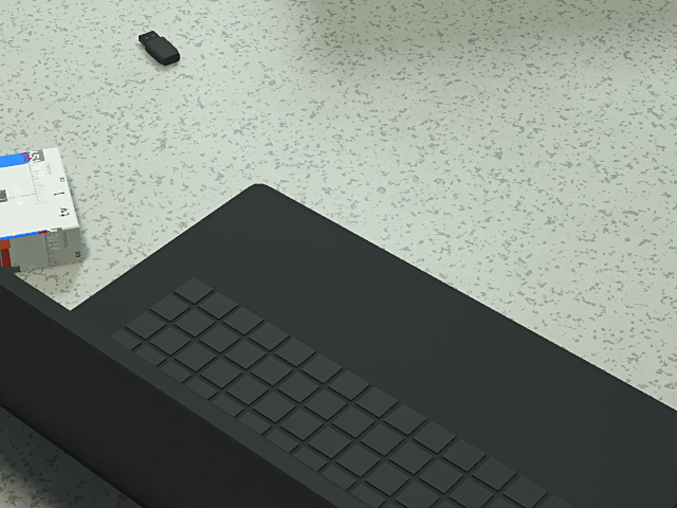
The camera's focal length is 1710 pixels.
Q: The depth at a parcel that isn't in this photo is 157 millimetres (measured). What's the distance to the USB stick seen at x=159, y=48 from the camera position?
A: 1151 millimetres.
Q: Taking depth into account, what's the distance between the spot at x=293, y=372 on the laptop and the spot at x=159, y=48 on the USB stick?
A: 327 millimetres.
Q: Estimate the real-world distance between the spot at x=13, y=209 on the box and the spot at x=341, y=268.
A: 194 millimetres.
